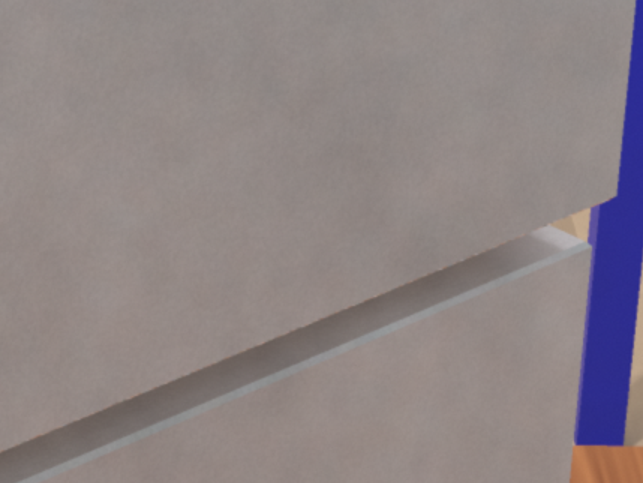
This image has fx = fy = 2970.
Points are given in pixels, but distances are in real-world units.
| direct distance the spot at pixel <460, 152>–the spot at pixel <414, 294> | 4 cm |
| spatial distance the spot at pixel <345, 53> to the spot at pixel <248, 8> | 3 cm |
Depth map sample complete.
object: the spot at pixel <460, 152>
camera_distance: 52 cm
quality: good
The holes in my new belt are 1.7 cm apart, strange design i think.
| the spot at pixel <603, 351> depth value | 229 cm |
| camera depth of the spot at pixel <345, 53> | 49 cm |
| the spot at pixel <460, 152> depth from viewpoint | 52 cm |
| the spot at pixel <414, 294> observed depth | 54 cm |
